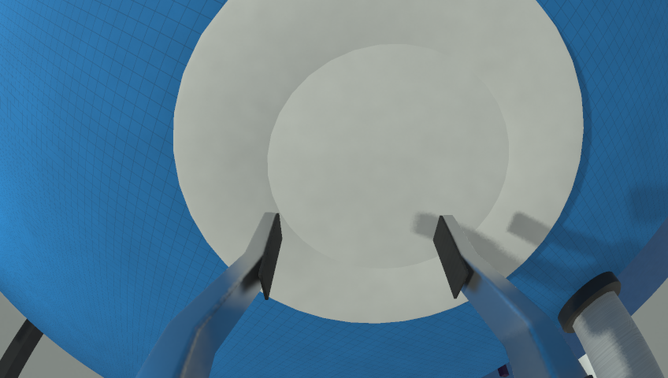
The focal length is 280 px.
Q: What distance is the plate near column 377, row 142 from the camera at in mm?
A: 136 millimetres
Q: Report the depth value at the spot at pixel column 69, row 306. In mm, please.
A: 280 millimetres
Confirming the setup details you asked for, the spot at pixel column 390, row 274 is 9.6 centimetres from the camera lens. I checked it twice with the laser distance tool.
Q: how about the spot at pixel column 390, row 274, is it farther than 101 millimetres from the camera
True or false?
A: false
